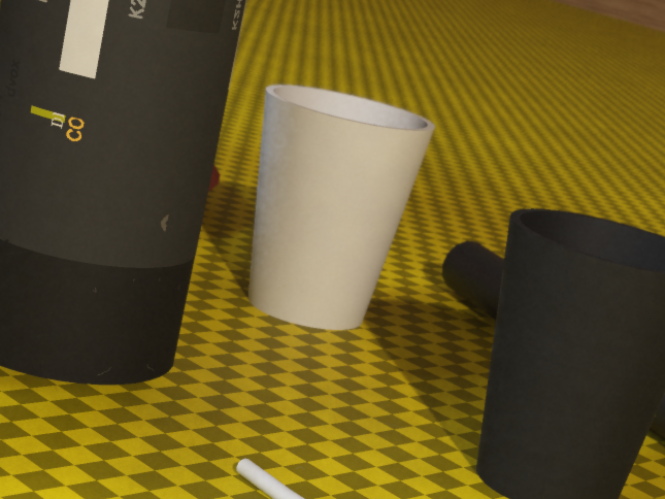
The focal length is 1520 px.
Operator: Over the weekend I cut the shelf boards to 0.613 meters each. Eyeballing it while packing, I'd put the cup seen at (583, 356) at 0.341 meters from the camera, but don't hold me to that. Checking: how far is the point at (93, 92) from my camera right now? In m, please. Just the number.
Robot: 0.46
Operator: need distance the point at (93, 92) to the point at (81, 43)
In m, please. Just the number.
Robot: 0.015
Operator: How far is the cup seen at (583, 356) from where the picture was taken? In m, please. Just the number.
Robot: 0.446
